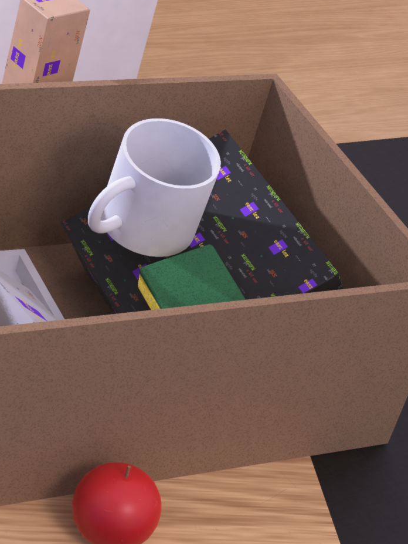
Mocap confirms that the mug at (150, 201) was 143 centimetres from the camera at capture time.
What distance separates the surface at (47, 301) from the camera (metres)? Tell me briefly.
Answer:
Depth: 1.52 m.
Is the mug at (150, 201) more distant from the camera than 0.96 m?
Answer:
yep
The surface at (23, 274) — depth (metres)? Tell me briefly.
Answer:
It's 1.56 m away.
